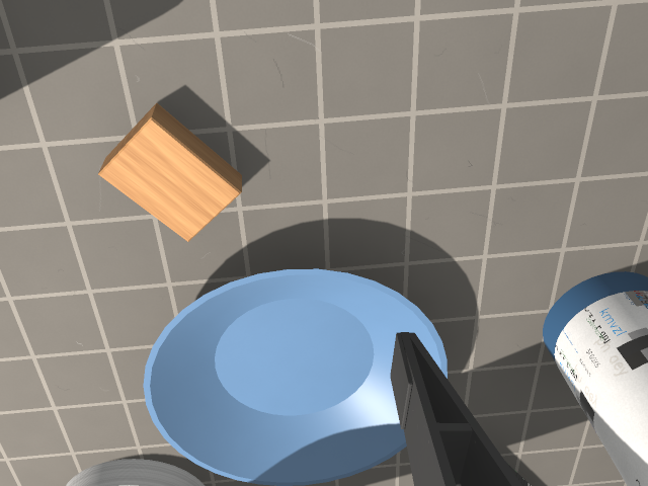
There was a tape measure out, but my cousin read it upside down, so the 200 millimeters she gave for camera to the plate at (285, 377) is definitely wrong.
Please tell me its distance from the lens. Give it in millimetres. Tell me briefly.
Roughly 312 millimeters.
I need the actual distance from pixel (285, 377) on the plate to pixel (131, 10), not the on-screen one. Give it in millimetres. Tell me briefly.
Roughly 186 millimeters in a straight line.
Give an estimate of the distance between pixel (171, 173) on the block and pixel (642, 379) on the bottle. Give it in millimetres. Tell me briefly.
Approximately 203 millimeters.
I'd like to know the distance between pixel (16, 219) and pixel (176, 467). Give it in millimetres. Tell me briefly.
About 174 millimeters.
